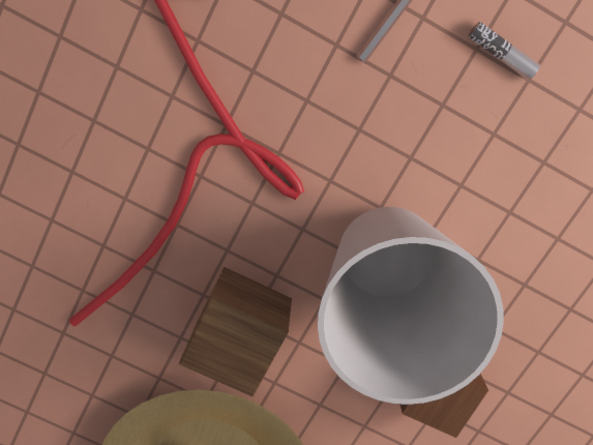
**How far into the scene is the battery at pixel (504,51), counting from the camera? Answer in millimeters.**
340 mm.

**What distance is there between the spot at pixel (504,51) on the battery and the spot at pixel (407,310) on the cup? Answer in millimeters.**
164 mm.

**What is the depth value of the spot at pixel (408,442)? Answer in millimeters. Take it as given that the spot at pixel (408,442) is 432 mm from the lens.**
432 mm.

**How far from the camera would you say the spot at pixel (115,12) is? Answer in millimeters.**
351 mm.

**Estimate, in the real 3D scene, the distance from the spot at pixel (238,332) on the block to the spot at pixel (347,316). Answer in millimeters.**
65 mm.

